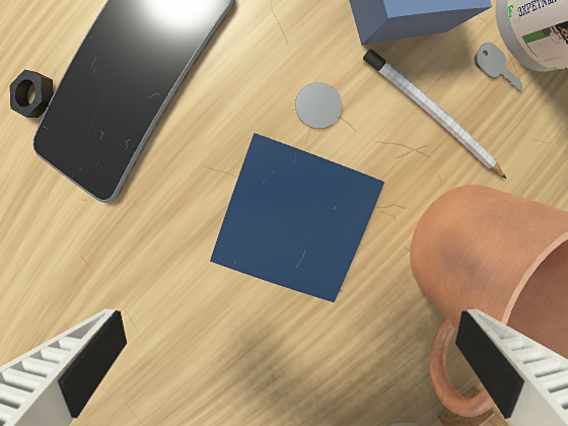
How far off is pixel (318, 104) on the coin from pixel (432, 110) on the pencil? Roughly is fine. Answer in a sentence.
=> As the crow flies, pixel (432, 110) on the pencil to pixel (318, 104) on the coin is 6 centimeters.
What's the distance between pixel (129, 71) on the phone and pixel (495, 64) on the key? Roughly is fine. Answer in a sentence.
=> The 3D distance between pixel (129, 71) on the phone and pixel (495, 64) on the key comes to 21 centimeters.
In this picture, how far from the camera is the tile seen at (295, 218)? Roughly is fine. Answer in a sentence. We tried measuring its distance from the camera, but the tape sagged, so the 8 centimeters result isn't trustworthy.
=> The depth of the tile seen at (295, 218) is 21 centimeters.
